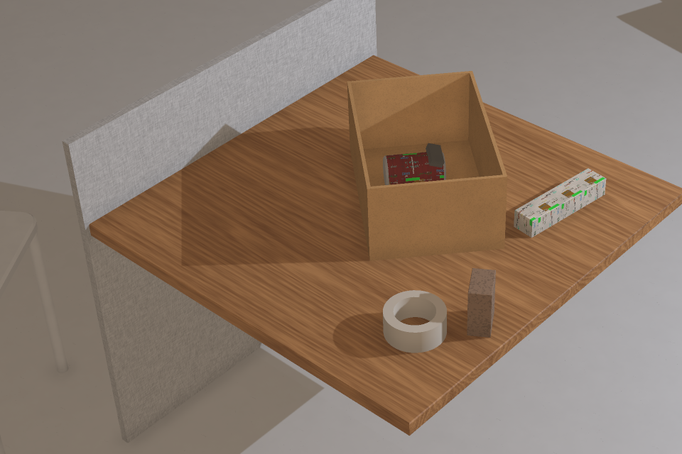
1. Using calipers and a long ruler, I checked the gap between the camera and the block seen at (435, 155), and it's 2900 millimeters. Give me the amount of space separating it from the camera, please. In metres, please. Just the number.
2.9
